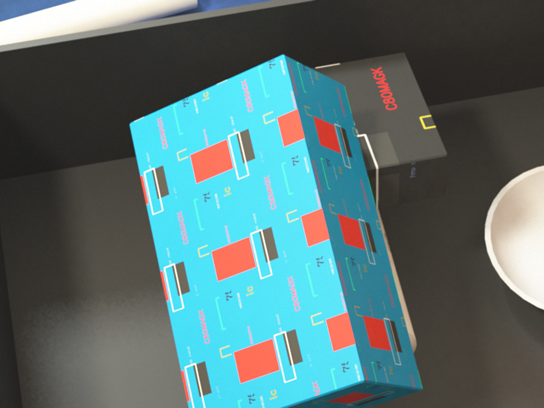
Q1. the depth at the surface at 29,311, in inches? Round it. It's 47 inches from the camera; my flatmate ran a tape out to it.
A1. 47 inches

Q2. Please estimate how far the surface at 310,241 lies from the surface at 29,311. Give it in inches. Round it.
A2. roughly 12 inches

